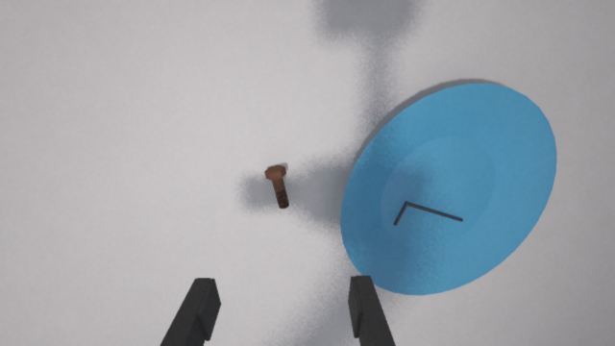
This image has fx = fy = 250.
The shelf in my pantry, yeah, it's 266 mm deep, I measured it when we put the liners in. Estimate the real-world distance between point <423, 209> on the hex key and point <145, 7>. 278 mm or so.
